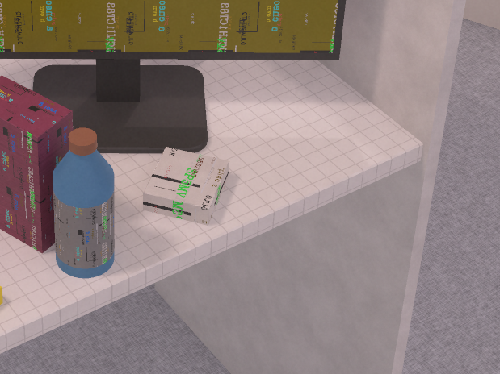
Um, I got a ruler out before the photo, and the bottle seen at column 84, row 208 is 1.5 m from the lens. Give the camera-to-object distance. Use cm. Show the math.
Depth = 150.0 cm (given)
There's nothing to calculate: the depth is 150.0 cm.
